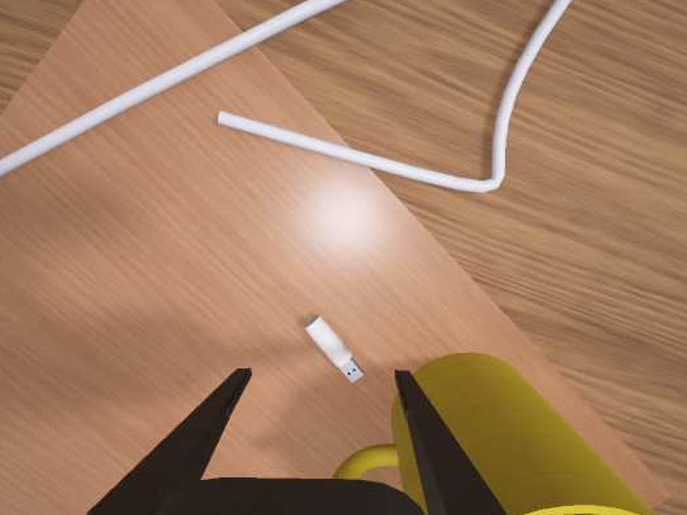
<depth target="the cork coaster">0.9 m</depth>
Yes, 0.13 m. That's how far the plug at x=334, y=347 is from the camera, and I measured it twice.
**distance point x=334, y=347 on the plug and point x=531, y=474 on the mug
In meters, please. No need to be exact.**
Roughly 0.07 m.

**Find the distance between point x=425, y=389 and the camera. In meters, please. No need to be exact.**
Roughly 0.13 m.

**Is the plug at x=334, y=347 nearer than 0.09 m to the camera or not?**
No.

